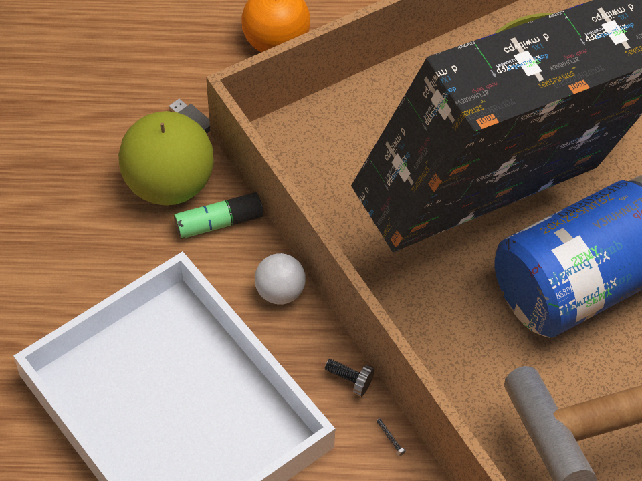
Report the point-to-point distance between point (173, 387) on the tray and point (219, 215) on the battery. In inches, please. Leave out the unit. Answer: 6
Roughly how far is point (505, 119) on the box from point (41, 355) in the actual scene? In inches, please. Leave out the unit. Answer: 15.8
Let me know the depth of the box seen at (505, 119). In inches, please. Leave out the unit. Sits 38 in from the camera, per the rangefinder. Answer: 38
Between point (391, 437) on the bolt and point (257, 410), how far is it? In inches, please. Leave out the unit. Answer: 4
